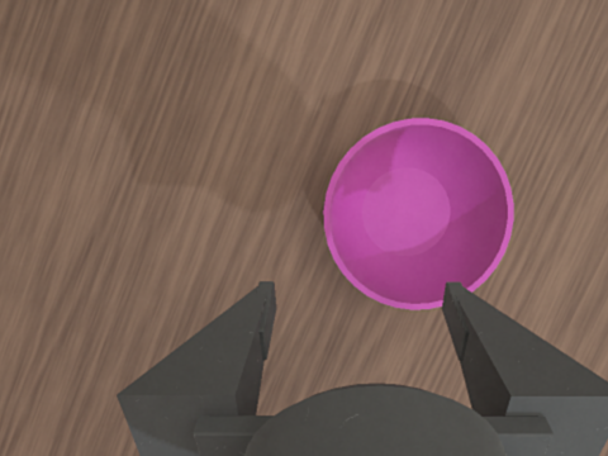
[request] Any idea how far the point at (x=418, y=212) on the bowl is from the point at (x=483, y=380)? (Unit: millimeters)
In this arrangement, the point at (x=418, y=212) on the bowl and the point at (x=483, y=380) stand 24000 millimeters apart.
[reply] It looks closer to 122 millimeters, so I'd double-check that 24000 millimeters.
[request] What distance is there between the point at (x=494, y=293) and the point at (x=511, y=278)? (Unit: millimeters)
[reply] Just about 13 millimeters.
